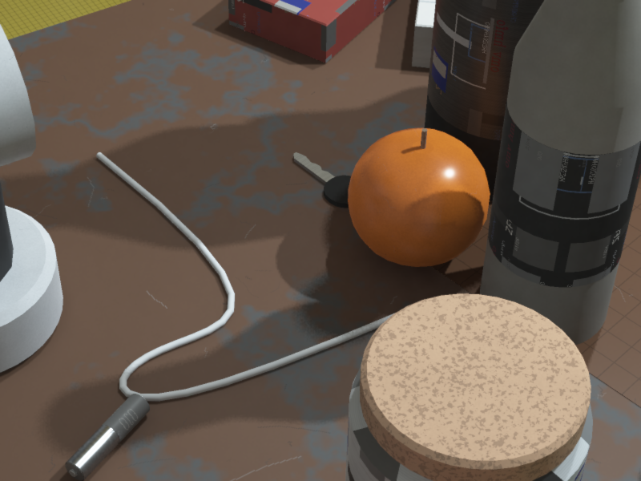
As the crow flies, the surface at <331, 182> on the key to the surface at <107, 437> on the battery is 19.5 centimeters.
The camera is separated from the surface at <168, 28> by 78.8 centimeters.
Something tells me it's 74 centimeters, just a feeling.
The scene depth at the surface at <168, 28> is 78.8 centimeters.
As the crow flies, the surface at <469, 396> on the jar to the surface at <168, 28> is 40.3 centimeters.
